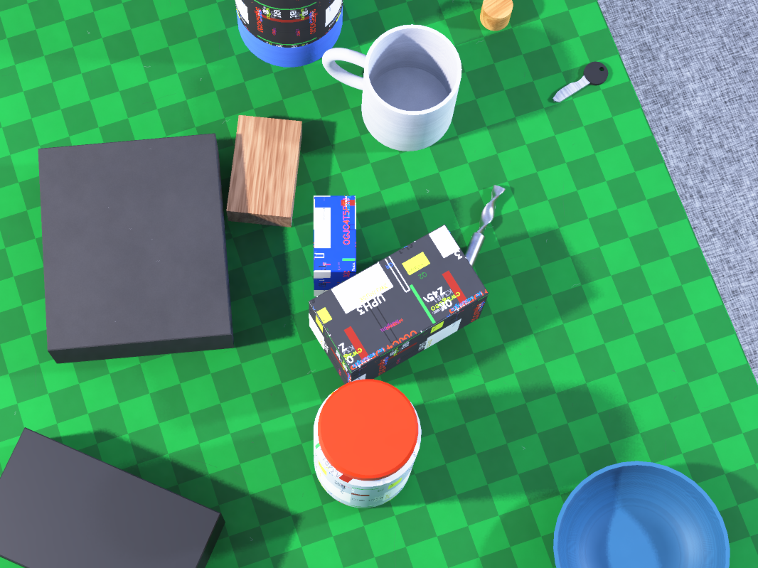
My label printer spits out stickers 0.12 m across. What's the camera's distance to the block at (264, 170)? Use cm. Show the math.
True span ~ 5.2 cm
Opposite edges: (232, 167), (296, 174)
Span in the image = sqrt((296 - 232)**2 + (174 - 167)**2) = 64 px
Focal length ~ 1590 px
Distance from the camera = focal length * true span / span in the image = 1590 * 5.2 / 64 = 129.2 cm
